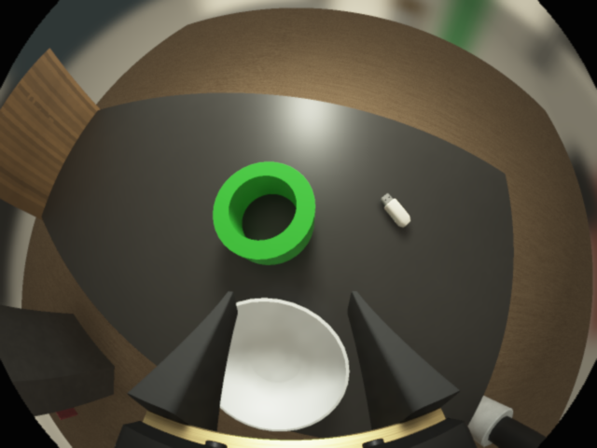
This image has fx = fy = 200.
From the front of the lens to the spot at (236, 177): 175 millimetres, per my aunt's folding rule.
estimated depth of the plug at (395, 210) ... 186 millimetres.
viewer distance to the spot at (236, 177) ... 175 millimetres.
